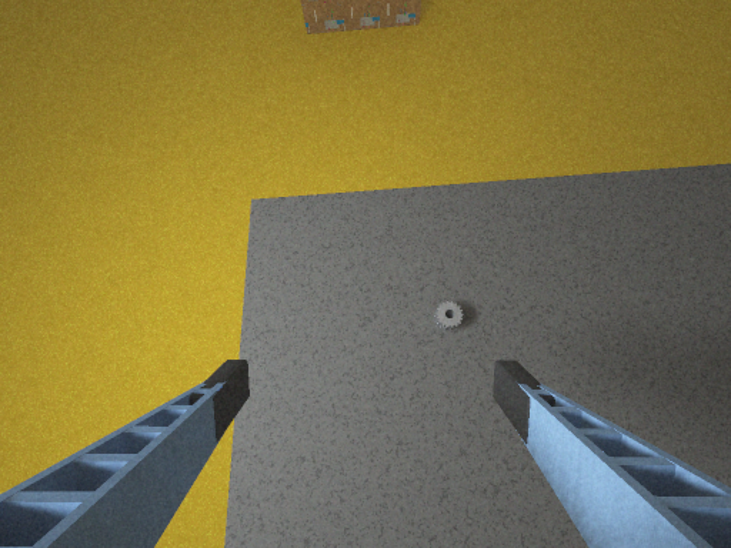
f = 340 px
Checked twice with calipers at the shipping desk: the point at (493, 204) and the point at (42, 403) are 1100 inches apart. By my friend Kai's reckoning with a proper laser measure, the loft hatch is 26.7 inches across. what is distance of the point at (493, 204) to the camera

15.2 inches

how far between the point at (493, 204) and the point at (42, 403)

Roughly 54.3 inches. The 1100 inches figure must have the wrong number or unit.

